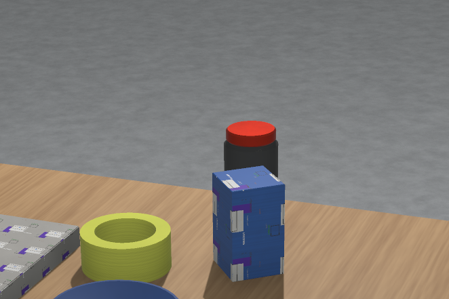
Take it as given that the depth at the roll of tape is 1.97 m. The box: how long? 0.18 m
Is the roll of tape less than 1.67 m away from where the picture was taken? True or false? false
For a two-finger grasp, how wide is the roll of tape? 0.14 m
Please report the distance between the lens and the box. 1.95 m
